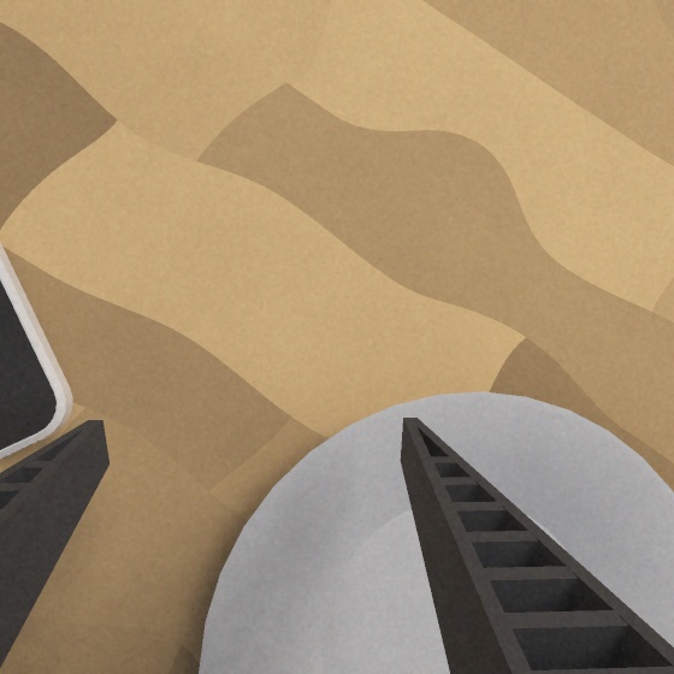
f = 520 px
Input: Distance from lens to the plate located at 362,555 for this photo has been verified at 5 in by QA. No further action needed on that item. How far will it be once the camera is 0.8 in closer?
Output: 4.2 in.
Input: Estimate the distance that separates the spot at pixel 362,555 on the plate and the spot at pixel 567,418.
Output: 2.3 in.
